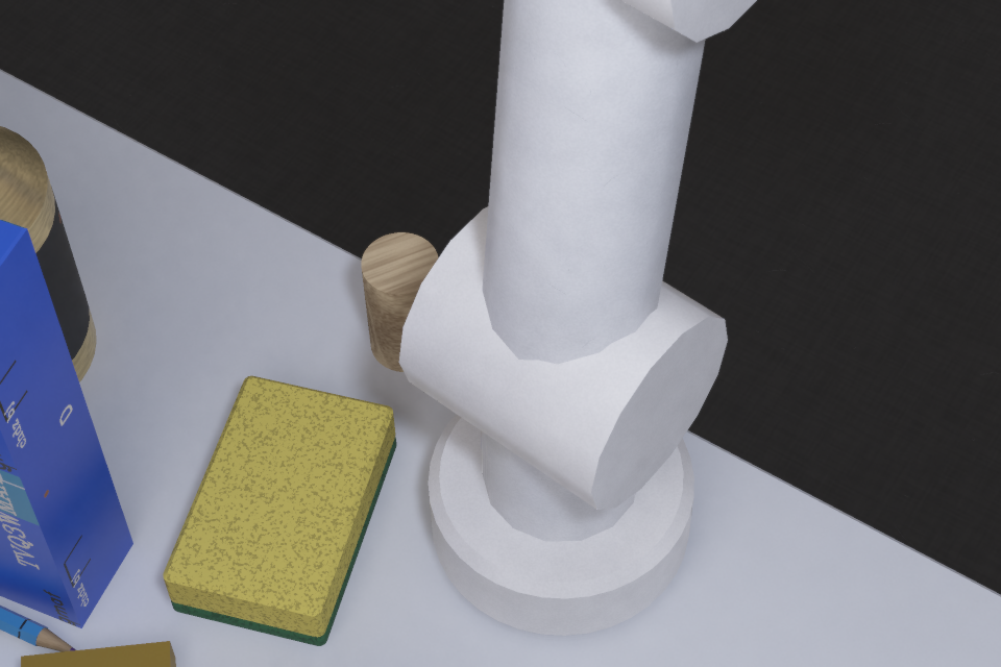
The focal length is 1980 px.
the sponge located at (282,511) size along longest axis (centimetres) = 8.9
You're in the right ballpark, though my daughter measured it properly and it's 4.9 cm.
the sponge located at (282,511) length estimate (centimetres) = 4.9
